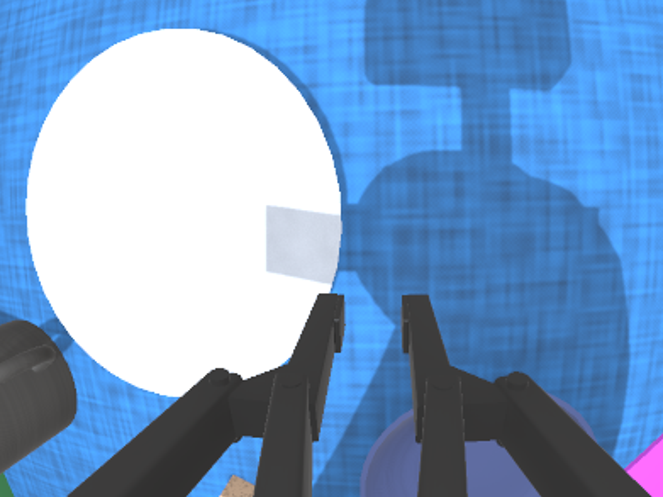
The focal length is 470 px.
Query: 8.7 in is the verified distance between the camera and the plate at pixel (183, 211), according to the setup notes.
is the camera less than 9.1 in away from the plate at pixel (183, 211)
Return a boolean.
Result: true
